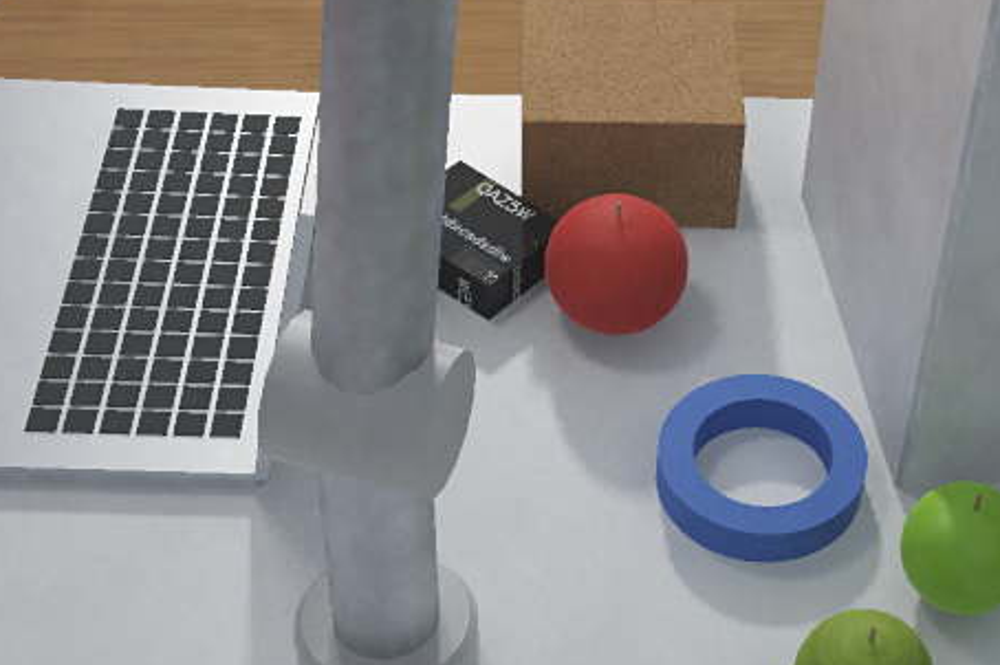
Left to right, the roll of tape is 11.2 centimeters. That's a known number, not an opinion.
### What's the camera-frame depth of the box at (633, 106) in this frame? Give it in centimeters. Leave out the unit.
120.1

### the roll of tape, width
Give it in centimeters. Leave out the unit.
11.2

